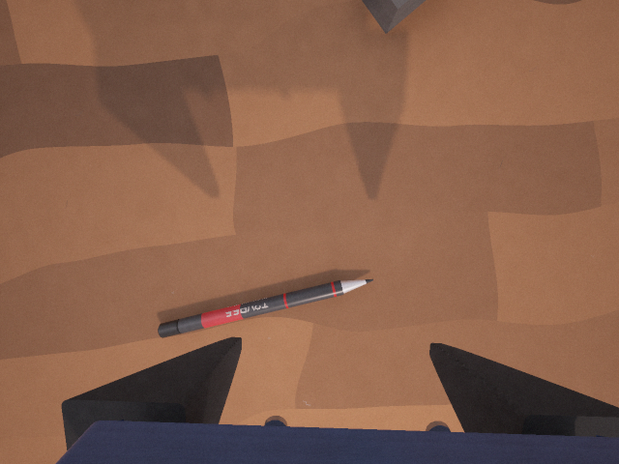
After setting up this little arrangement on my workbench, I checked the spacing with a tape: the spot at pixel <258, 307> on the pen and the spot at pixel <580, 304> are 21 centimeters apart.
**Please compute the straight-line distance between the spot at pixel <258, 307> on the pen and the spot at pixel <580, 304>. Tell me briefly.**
According to the information above, 21 centimeters.

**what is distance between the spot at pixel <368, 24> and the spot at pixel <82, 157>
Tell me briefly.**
19 centimeters

